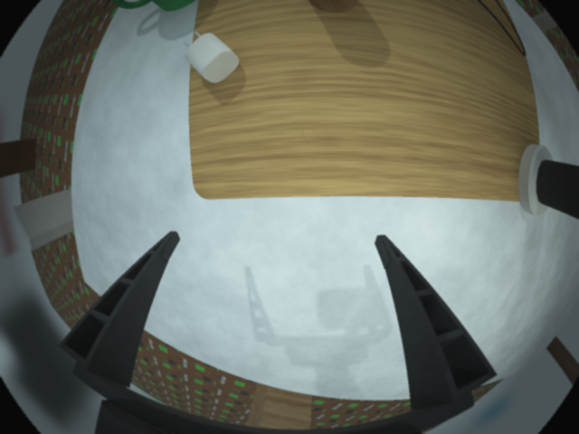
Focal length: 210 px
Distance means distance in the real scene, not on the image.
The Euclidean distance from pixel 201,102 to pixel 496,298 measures 44.2 cm.
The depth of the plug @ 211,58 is 10.8 cm.
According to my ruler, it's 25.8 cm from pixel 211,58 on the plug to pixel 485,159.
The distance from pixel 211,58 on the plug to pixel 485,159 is 25.8 cm.
